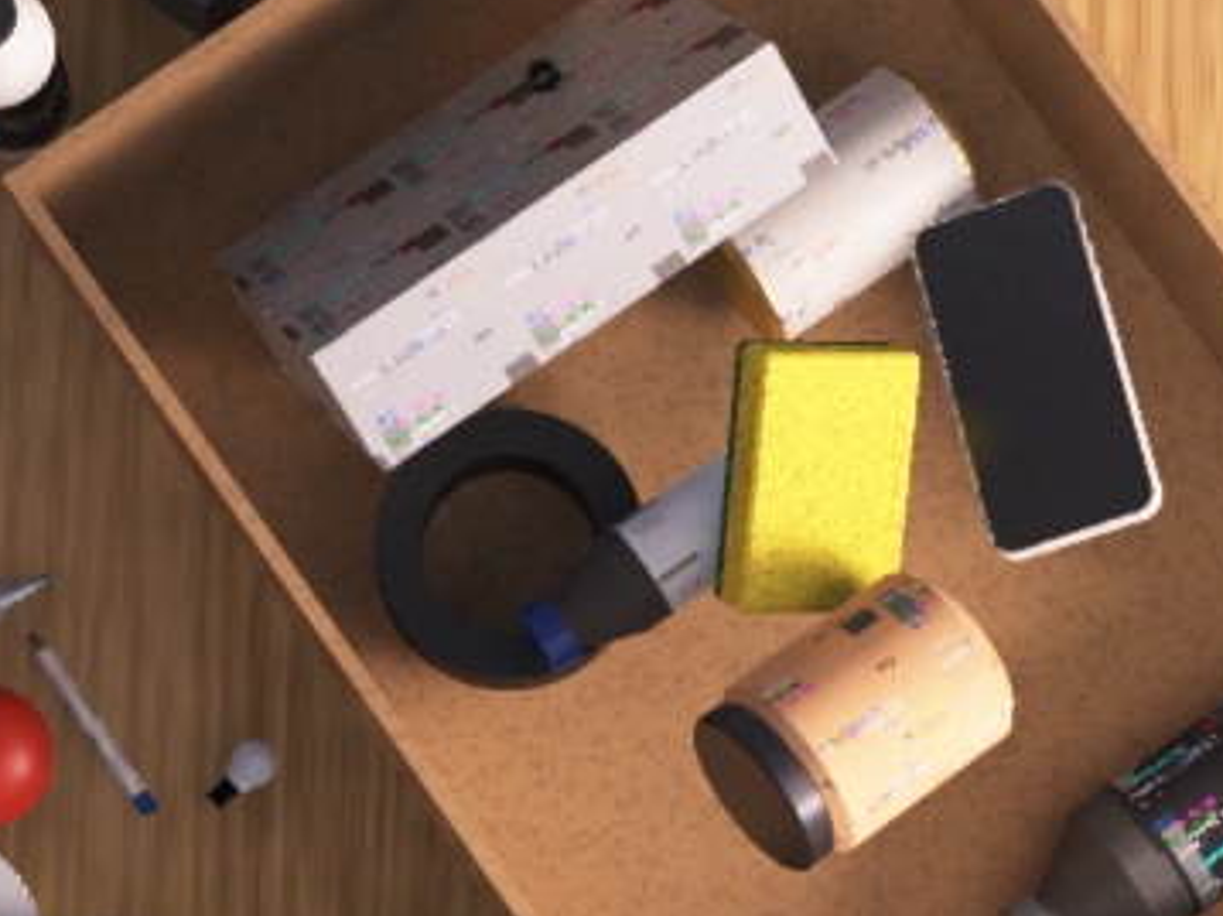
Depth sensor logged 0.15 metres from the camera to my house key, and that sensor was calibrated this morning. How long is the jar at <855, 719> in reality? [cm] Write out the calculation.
Depth ≈ 176.8 cm
Opposite edges: (727, 812), (979, 630)
Apparent size = sqrt((979 - 727)^2 + (812 - 630)^2) = 311 px
Focal length ≈ 4430 px
Real size = depth * apparent size / focal length = 176.8 * 311 / 4430 = 12.4 cm
